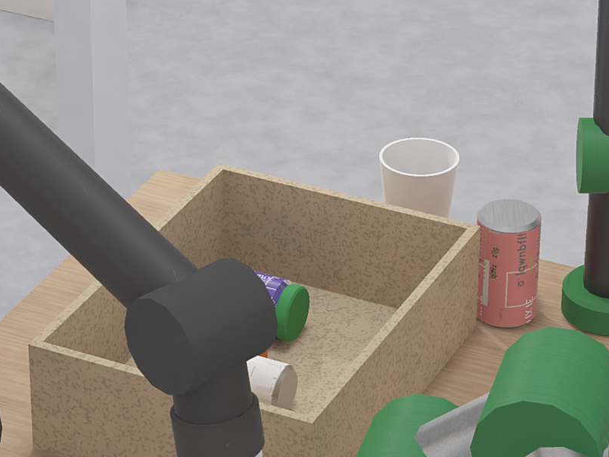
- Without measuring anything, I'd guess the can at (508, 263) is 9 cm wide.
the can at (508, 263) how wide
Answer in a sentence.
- Measured across, the can at (508, 263) comes to 6 cm.
